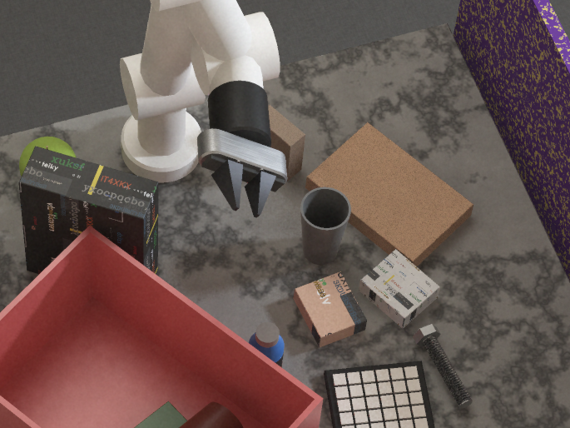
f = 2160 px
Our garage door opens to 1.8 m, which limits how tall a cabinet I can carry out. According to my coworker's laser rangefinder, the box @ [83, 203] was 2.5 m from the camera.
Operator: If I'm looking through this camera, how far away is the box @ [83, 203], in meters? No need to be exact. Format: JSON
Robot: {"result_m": 2.5}
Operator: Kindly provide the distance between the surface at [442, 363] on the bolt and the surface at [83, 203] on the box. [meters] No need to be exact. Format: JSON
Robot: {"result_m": 0.5}
